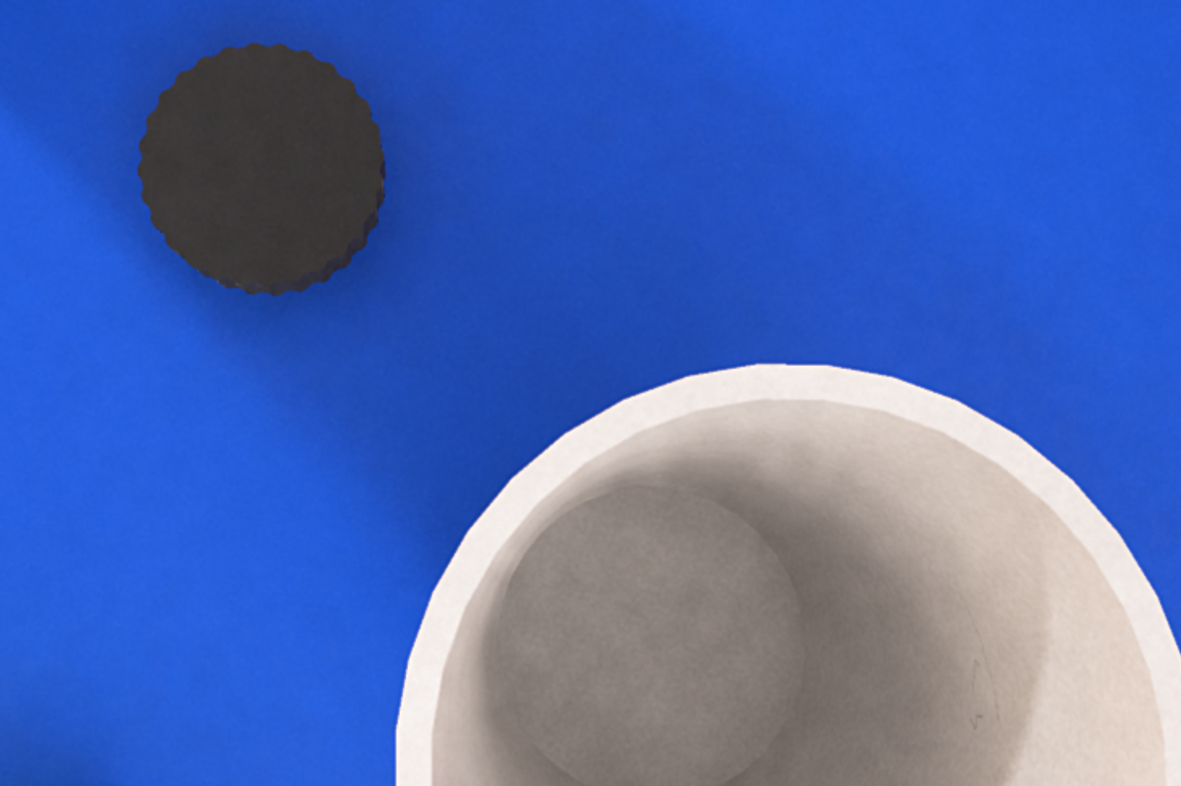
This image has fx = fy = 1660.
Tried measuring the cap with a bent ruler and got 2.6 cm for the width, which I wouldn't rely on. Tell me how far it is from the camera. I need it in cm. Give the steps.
True size ~ 3.3 cm
Opposite edges: (138, 169), (384, 169)
Size in the image = 384 - 138 = 246 px
Depth = focal length * true size / size in the image = 1660 * 3.3 / 246 = 22.3 cm
